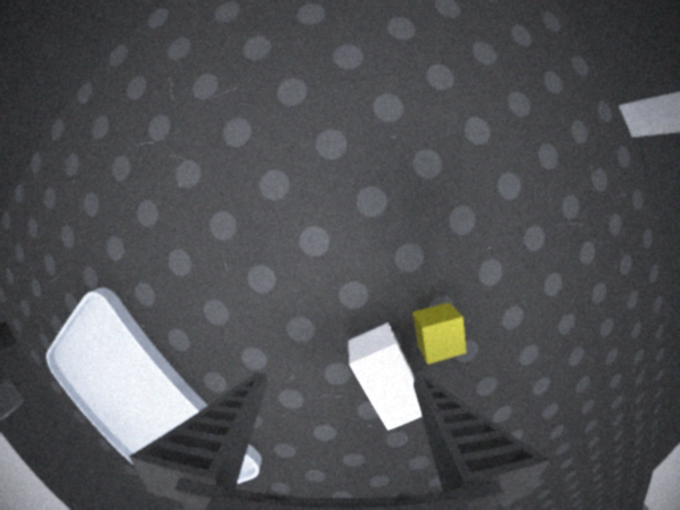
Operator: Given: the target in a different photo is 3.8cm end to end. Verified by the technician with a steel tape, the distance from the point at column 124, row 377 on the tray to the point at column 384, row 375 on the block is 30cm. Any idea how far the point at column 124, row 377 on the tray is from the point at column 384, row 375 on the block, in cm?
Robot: 30cm
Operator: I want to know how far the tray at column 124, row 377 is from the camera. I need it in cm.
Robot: 28.4cm
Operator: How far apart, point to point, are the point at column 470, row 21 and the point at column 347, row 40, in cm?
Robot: 12.4cm
